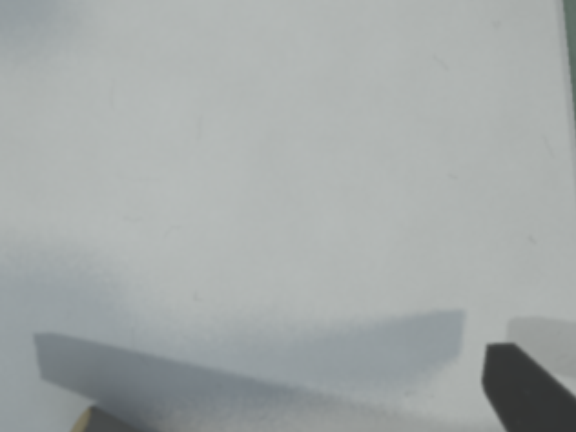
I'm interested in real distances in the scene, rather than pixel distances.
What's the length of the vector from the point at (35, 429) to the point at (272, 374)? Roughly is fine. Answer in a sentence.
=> The direct distance between the point at (35, 429) and the point at (272, 374) works out to 5 centimeters.
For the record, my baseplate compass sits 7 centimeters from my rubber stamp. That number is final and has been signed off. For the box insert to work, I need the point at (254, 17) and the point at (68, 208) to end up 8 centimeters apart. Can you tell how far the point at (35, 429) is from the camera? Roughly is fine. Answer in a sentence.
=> The z-distance from the camera to the point at (35, 429) is 13 centimeters.
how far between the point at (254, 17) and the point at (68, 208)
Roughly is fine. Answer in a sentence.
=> A string stretched from the point at (254, 17) to the point at (68, 208) would measure 5 centimeters.
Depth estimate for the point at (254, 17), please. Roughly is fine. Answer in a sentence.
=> Measured from the camera, the point at (254, 17) is 11 centimeters away.
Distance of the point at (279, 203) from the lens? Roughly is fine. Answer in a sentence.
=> The camera sees the point at (279, 203) at a depth of 12 centimeters.
